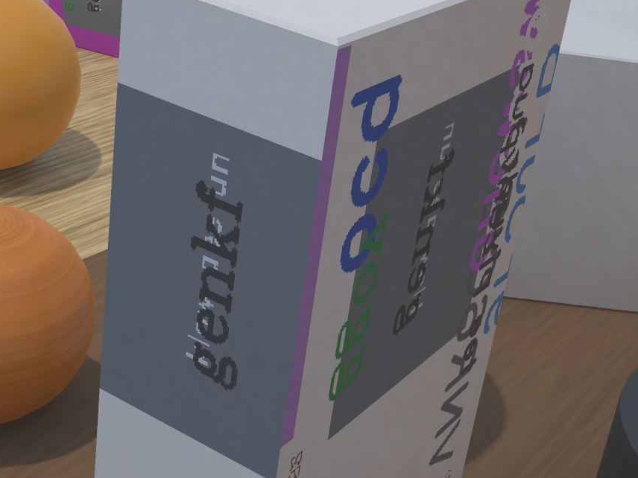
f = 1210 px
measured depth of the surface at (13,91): 0.46m
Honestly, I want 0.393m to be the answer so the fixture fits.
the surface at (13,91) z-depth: 0.46m
